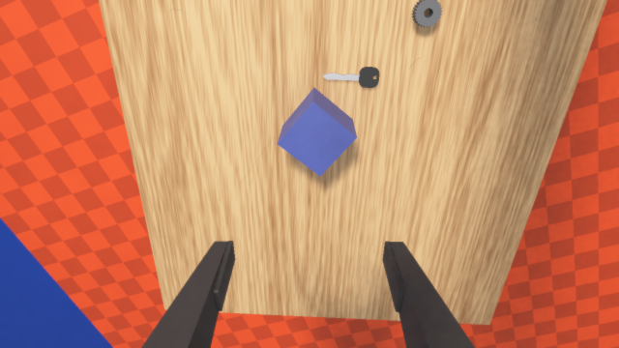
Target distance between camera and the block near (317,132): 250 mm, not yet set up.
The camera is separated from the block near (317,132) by 311 mm.
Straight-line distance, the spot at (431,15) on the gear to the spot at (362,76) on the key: 75 mm.
